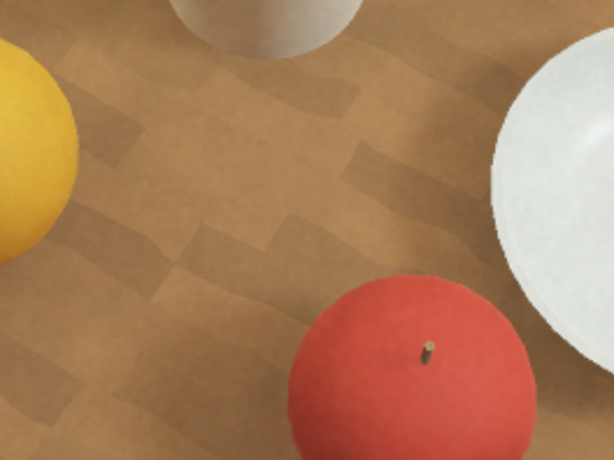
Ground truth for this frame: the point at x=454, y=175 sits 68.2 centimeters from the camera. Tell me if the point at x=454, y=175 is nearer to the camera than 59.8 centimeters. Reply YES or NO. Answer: NO
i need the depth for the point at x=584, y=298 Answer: 65.5 centimeters
